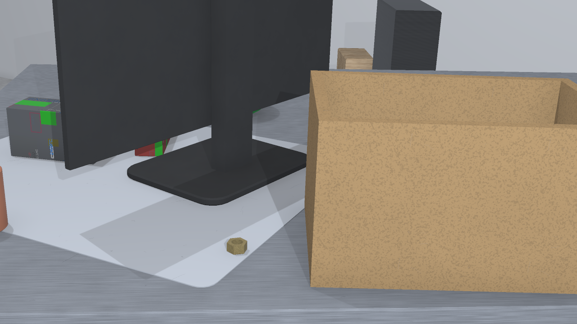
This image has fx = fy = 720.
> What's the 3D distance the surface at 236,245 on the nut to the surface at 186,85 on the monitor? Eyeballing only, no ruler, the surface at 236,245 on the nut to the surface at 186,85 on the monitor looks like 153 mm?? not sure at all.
241 mm
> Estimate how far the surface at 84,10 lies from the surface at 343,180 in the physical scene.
326 mm
